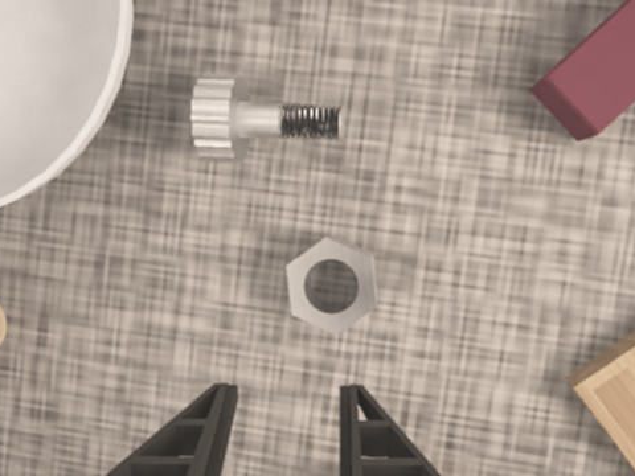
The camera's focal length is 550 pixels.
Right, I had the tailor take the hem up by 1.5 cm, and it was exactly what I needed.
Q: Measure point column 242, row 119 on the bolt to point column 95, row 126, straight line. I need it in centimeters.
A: The distance is about 6 cm.
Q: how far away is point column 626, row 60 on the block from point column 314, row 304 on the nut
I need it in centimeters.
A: 16.6 cm
